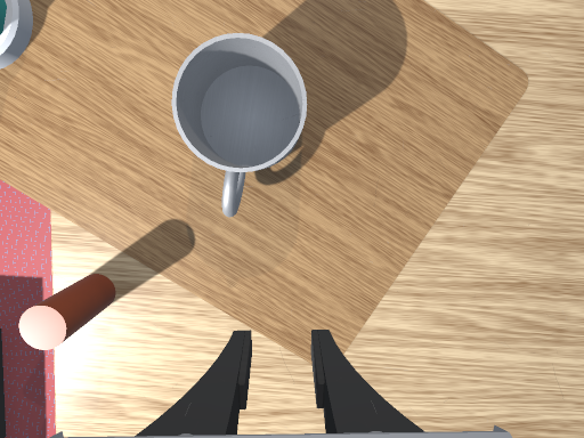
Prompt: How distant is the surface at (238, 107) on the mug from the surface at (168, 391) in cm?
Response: 27.5 centimeters

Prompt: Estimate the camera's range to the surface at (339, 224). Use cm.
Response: 35 centimeters

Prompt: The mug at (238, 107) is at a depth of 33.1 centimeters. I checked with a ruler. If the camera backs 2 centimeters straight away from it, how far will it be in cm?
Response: 35.1 centimeters

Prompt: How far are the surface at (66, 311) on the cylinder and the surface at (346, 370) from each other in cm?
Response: 25.8 centimeters

